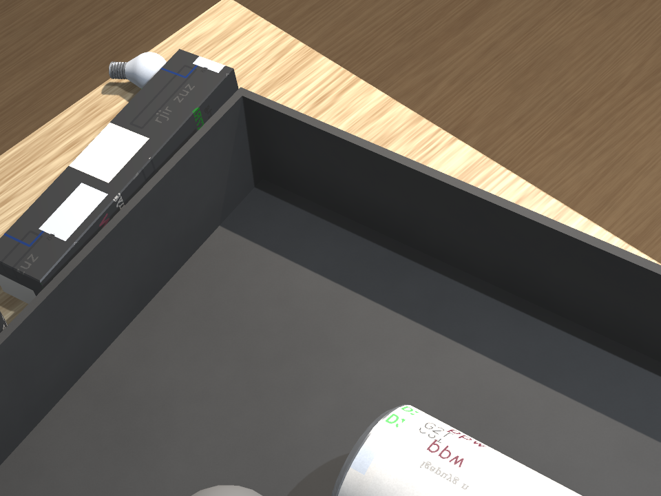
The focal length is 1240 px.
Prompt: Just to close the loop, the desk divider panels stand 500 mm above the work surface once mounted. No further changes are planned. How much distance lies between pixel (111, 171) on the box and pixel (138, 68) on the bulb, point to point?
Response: In the real scene, pixel (111, 171) on the box and pixel (138, 68) on the bulb are separated by 106 mm, point to point.

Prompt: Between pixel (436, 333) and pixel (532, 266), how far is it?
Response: Taking depth into account, pixel (532, 266) and pixel (436, 333) are 65 mm apart.

